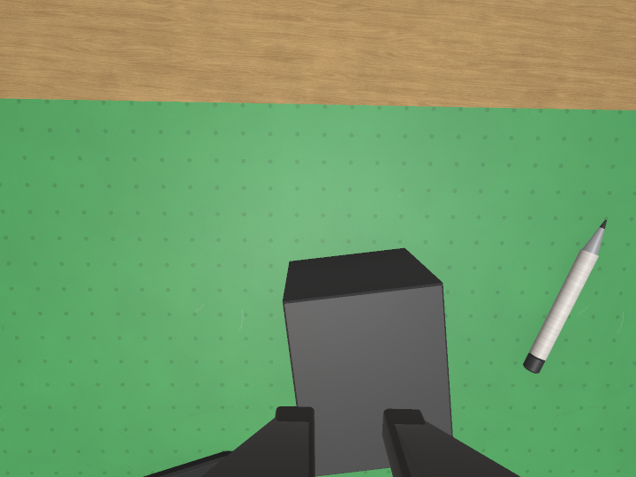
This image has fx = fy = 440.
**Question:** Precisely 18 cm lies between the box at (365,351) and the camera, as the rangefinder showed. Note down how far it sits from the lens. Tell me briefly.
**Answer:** 18 cm from the camera.

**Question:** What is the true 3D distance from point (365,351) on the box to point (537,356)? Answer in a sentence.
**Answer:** I get 12.8 cm.

